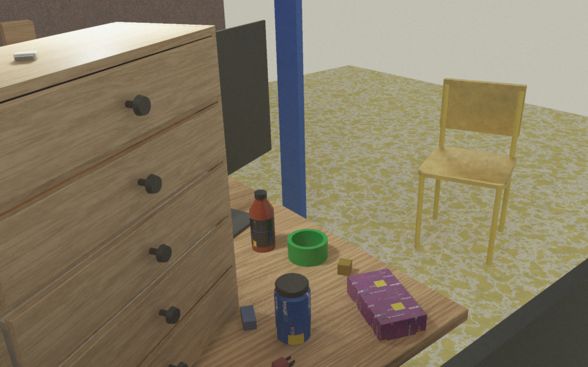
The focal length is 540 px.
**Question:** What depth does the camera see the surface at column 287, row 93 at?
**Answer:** around 107.8 in

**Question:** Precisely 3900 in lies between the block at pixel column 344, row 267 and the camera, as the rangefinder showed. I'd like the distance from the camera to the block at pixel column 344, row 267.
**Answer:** Roughly 47.7 in. The 3900 in figure must have the wrong number or unit.

